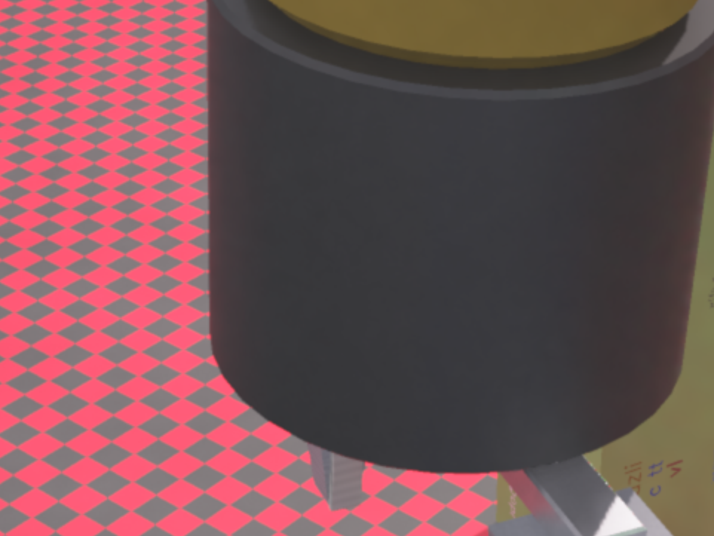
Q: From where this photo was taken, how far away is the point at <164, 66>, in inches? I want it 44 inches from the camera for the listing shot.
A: 43
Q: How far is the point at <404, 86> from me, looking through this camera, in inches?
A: 9.7
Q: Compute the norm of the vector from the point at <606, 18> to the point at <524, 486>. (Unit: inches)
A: 2.7
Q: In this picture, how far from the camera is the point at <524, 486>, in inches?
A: 11
